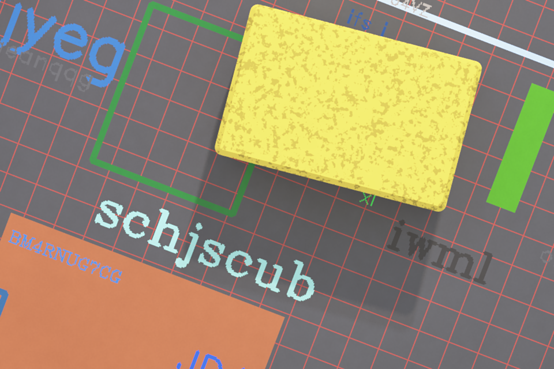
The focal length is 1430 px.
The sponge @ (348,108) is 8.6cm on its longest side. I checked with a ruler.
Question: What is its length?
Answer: 8.6cm

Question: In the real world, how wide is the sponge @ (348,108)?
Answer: roughly 5.6cm

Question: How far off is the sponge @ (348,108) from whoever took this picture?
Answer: roughly 51.4cm

